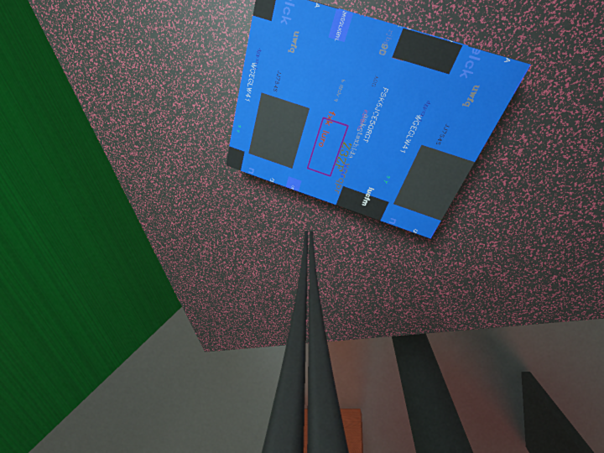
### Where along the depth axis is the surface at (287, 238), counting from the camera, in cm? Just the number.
29.4

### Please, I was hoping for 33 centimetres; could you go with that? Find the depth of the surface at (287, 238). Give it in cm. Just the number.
29.4

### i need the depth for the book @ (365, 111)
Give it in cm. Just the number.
21

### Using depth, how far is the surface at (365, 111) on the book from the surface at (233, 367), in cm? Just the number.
163.8

